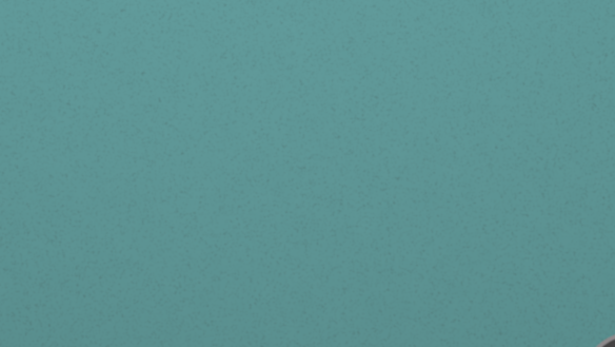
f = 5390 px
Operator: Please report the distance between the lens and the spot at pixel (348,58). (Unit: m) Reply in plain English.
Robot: Looks like 5.01 m.
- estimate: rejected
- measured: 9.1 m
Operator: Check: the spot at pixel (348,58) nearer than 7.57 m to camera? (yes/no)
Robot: No.
